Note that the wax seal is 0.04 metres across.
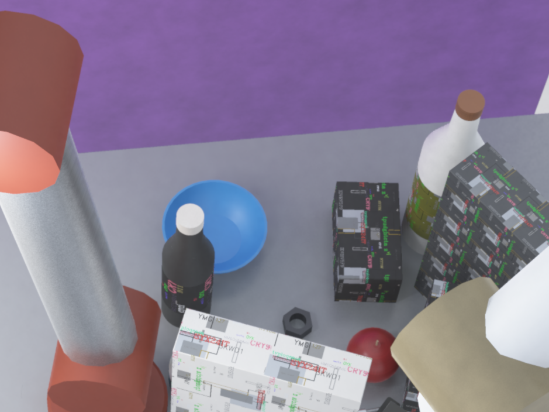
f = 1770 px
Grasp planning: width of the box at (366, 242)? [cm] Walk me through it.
Depth ≈ 210.5 cm
Opposite edges: (332, 242), (400, 241)
Span in the image = sqrt((400 - 332)^2 + (242 - 241)^2) = 68 px
True span = depth * span in the image / focal length = 210.5 * 68 / 1770 = 8.1 cm
